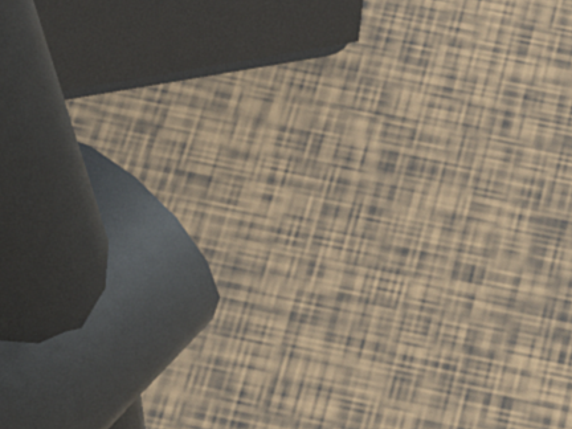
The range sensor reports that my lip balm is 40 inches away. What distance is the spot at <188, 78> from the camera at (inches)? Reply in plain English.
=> The depth of the spot at <188, 78> is 34.9 inches.
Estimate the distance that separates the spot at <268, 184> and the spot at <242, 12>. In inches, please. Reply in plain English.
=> The Euclidean distance from the spot at <268, 184> to the spot at <242, 12> measures 2.1 inches.
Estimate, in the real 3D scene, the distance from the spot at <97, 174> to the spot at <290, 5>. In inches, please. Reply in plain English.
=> The 3D distance between the spot at <97, 174> and the spot at <290, 5> comes to 9 inches.
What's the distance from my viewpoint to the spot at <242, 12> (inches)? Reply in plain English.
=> The distance between the lens and the spot at <242, 12> is 33.4 inches.
